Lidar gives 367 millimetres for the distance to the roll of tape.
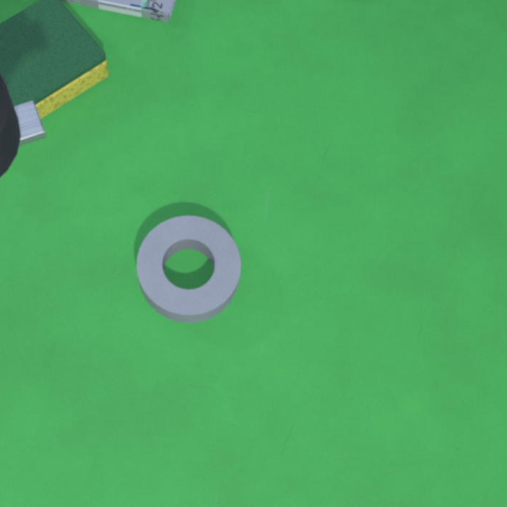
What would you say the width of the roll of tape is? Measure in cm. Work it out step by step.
Distance from the camera ≈ 36.7 cm (your figure)
Endpoints: (137, 269), (240, 269)
Apparent size = 240 − 137 = 103 px
Focal length ≈ 780 px
True size = distance from the camera × apparent size ÷ focal length = 36.7 × 103 ÷ 780 = 4.8 cm
